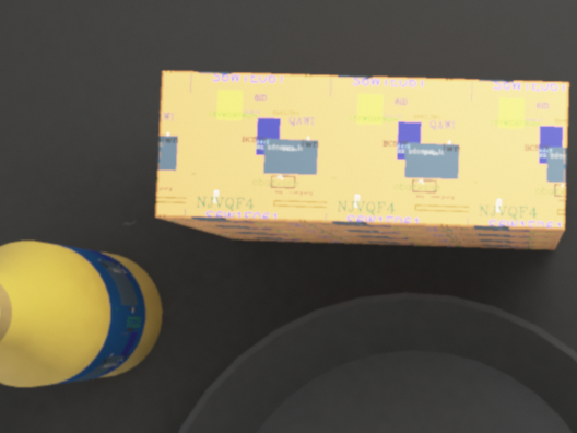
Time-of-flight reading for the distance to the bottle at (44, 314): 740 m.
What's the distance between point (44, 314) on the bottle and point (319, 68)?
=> Roughly 230 mm.
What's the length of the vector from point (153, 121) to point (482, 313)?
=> Roughly 191 mm.
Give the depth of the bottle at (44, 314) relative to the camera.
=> 740 m can't be right. It looks like about 745 mm.
